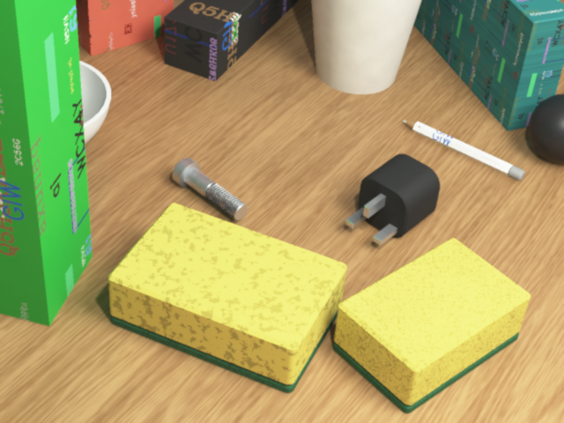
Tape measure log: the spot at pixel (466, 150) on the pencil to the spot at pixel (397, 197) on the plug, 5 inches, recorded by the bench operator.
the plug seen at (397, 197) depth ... 30 inches
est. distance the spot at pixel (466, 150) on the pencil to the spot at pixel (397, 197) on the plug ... 5 inches
